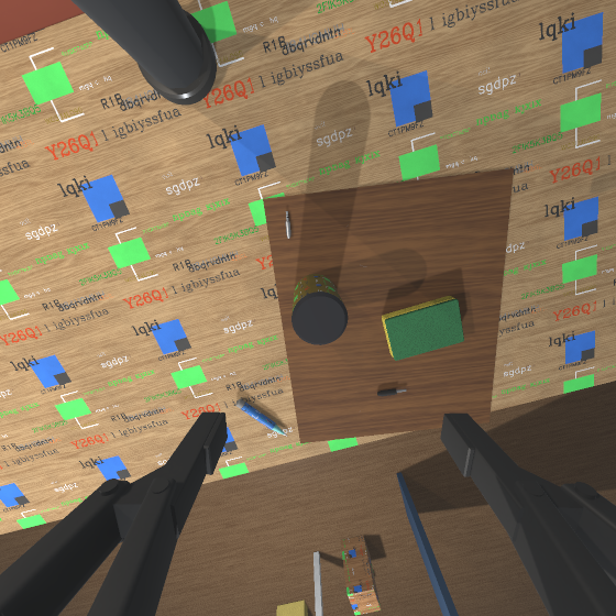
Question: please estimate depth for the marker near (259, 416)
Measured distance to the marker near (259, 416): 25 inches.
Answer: 25 inches

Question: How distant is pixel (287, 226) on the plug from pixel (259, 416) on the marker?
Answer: 17 inches

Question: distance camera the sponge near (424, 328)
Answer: 22 inches

